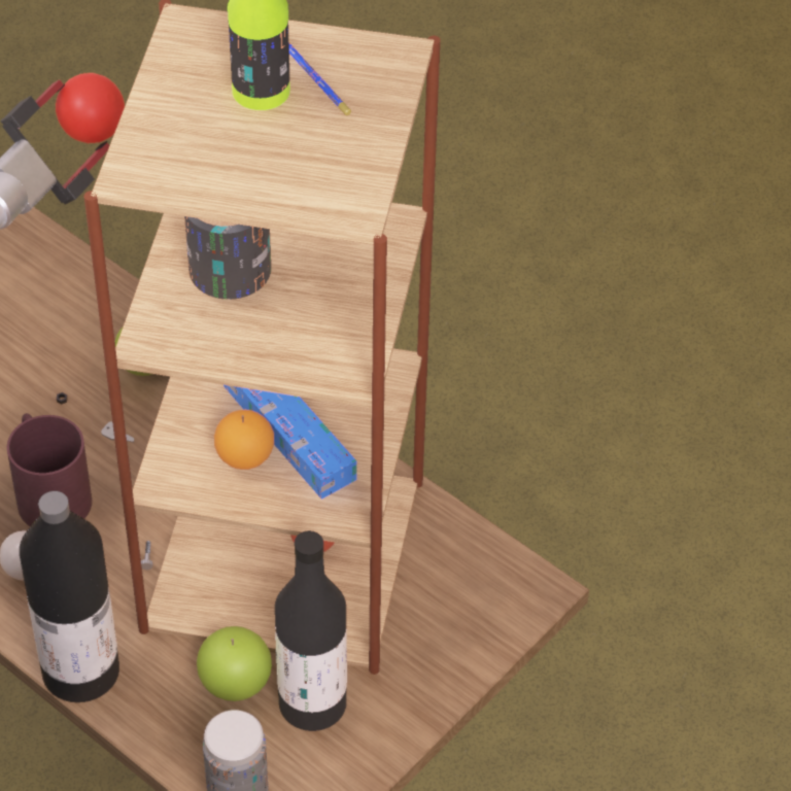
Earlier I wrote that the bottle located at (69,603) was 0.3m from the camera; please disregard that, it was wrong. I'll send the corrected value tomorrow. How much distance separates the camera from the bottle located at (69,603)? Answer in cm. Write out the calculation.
Actual size ≈ 8.6 cm
Edge pixels: (28, 604), (108, 589)
Size in pixels = √((108 − 28)² + (604 − 589)²) = 81 px
Focal length ≈ 2320 px
Depth = focal length × actual size / size in pixels = 2320 × 8.6 / 81 = 246.3 cm
